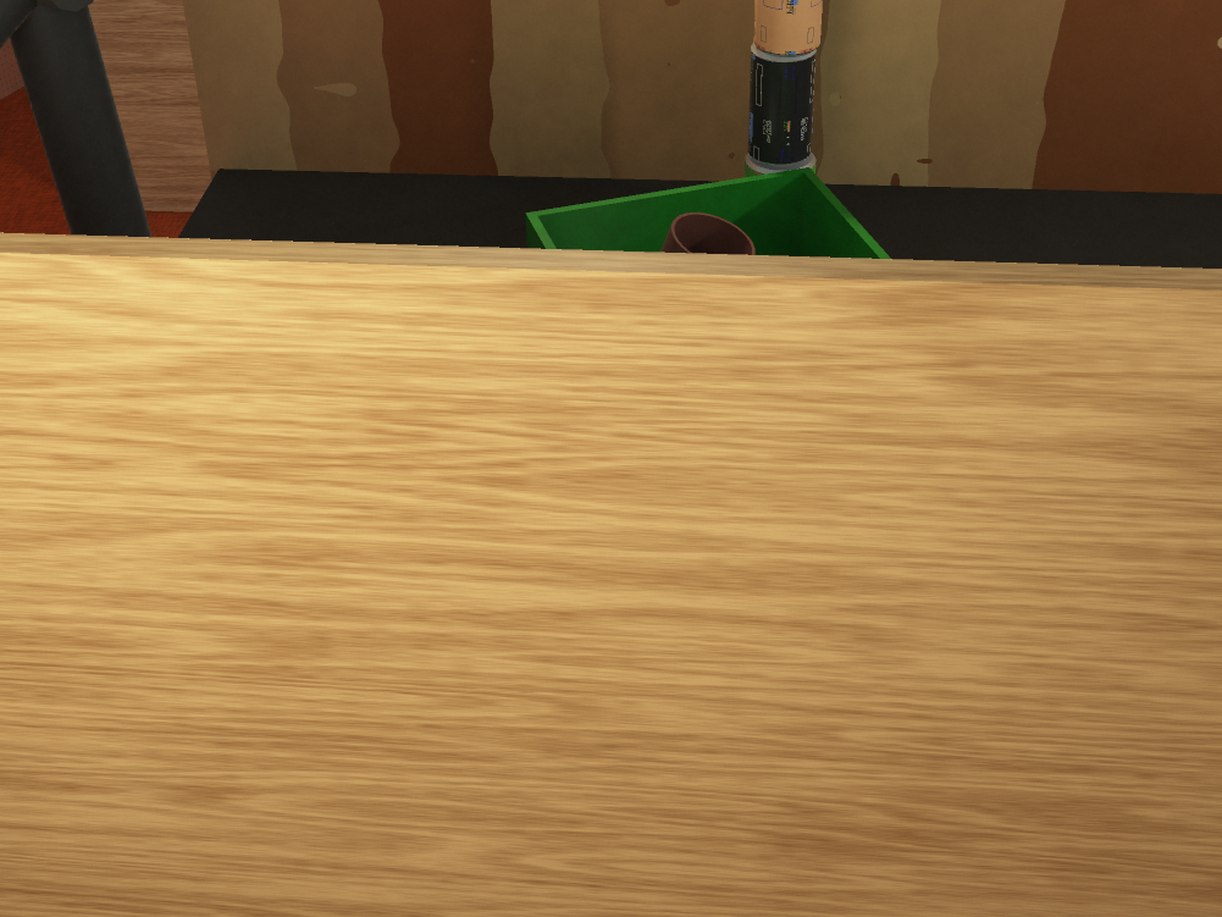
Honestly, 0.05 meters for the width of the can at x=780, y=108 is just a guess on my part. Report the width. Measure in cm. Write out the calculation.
Depth ≈ 179.1 cm
Edges: (749, 104), (812, 107)
Size in the image = √((812 - 749)² + (107 - 104)²) = 63 px
Focal length ≈ 1760 px
Physical size = depth · size in the image / focal length = 179.1 · 63 / 1760 = 6.4 cm
